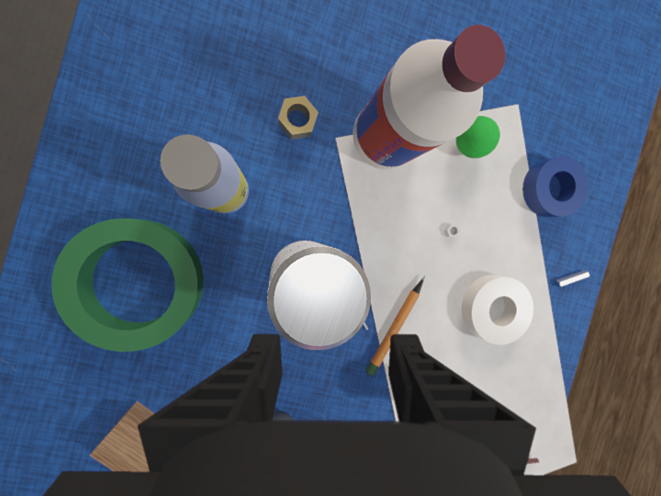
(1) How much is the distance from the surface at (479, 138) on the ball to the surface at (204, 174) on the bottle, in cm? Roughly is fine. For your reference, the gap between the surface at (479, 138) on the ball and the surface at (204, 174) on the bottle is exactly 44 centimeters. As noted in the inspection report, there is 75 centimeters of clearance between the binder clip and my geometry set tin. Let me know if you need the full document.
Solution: 44
